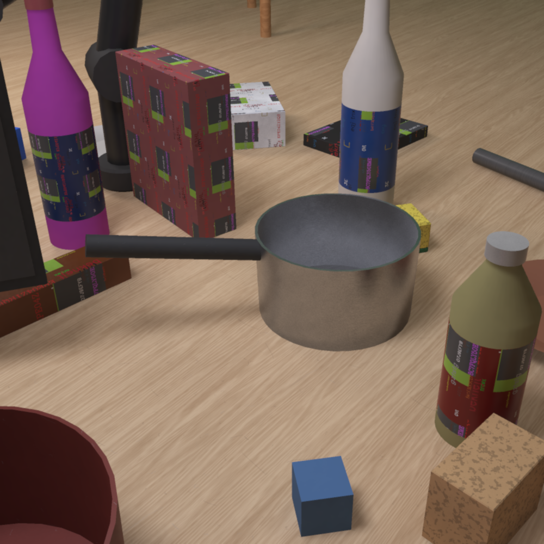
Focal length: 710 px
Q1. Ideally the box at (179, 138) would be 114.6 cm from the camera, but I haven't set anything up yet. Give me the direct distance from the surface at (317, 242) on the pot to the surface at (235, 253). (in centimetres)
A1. 15.7 cm

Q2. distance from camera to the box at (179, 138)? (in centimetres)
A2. 85.3 cm

